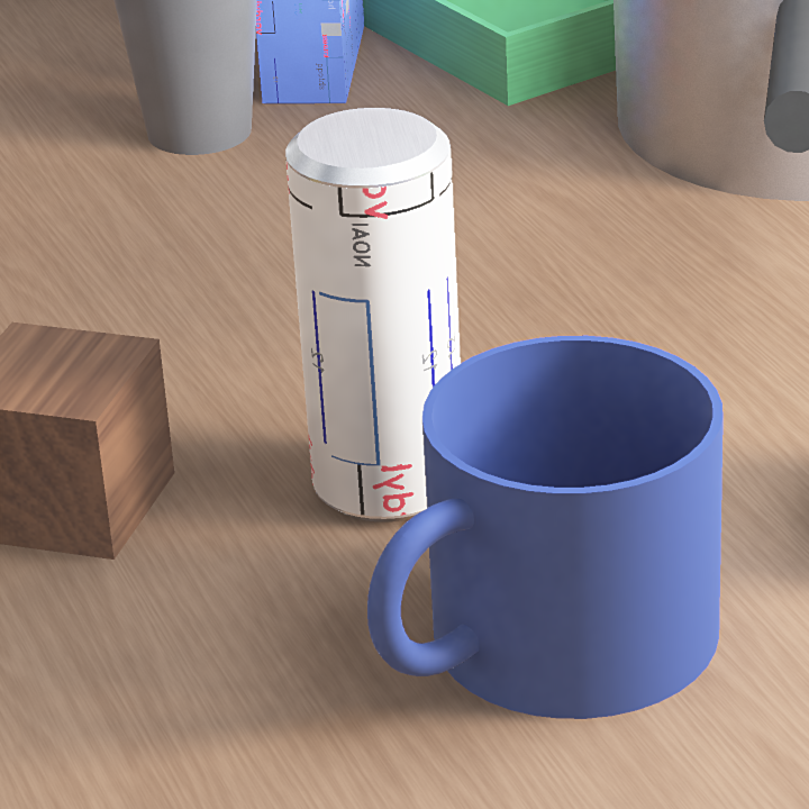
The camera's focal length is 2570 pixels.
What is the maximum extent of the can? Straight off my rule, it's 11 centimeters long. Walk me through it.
Actual size ≈ 11.0 cm (given)
Answer: 11.0 cm
